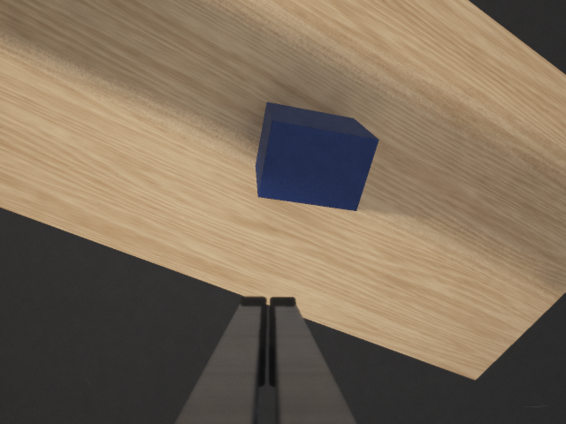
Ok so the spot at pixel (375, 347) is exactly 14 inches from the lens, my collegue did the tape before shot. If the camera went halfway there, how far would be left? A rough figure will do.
7 inches
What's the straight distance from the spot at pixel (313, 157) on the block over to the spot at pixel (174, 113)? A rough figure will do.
About 4 inches
